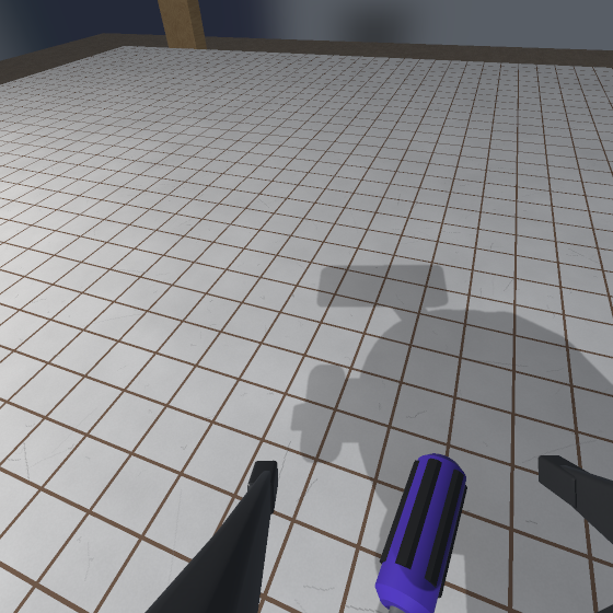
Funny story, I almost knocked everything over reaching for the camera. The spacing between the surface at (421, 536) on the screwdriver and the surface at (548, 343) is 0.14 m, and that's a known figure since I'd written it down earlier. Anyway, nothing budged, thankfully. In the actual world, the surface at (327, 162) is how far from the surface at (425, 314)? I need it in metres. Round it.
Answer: 0.23 m
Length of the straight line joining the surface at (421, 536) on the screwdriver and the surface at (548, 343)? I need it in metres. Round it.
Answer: 0.14 m
